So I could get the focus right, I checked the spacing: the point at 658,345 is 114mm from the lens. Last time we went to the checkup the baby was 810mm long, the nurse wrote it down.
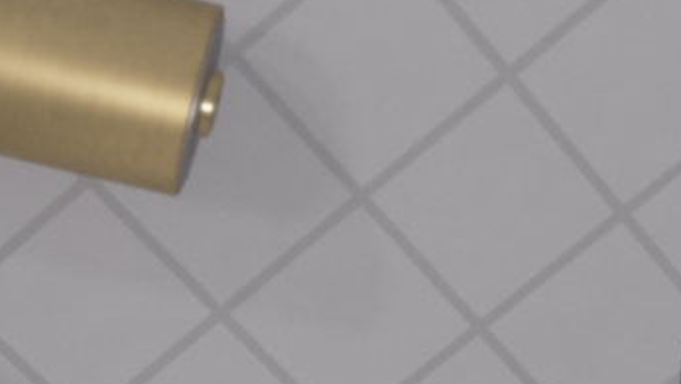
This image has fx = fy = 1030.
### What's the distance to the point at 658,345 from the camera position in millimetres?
It's 114 millimetres, as stated.

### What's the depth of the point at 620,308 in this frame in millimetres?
Depth: 113 millimetres.

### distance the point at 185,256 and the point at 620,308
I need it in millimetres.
I get 48 millimetres.

